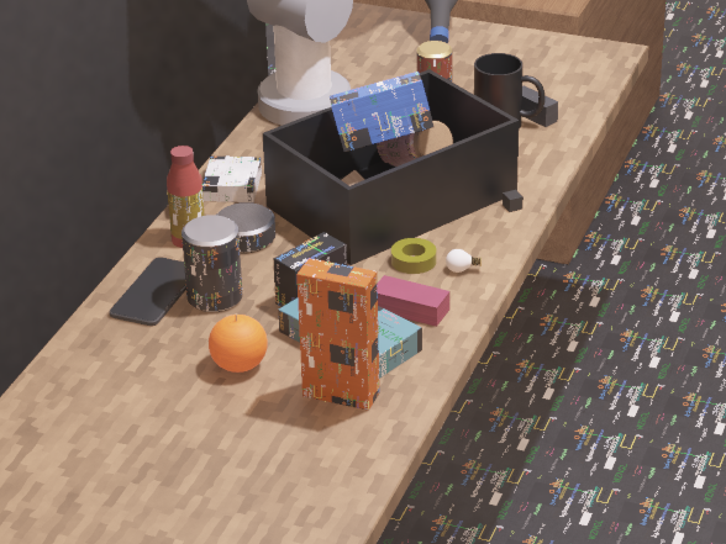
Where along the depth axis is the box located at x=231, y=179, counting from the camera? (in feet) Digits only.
9.6
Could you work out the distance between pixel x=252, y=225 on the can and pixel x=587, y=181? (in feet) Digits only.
4.3
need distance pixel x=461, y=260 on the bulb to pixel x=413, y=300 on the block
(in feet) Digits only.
0.4
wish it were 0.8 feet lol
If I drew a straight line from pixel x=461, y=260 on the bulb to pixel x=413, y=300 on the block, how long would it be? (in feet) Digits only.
0.4
